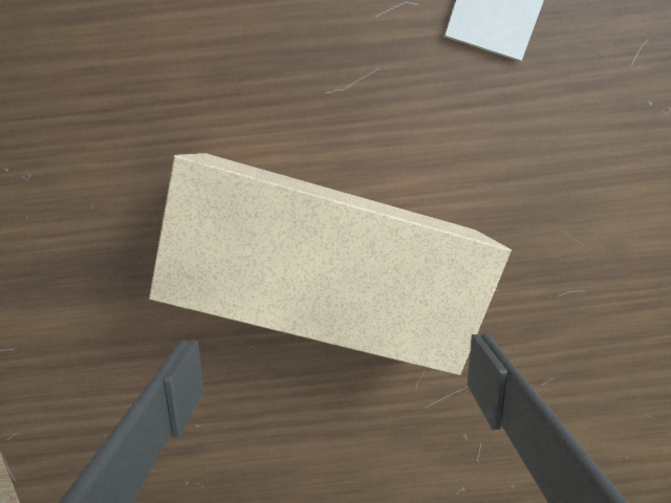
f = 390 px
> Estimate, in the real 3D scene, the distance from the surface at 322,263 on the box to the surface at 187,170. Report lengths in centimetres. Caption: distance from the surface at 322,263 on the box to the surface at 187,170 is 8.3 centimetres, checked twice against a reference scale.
8.3
